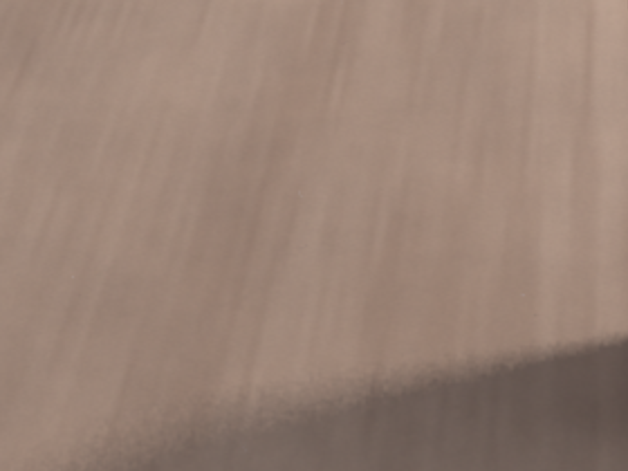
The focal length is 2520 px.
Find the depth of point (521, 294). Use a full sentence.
Point (521, 294) is at a depth of 17.7 in.
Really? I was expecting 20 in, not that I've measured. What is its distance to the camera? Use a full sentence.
Point (521, 294) is at a depth of 17.7 in.
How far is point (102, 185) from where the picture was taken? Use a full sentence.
The depth of point (102, 185) is 19.1 in.
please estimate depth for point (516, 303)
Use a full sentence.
In camera coordinates, point (516, 303) has a depth of 17.6 in.
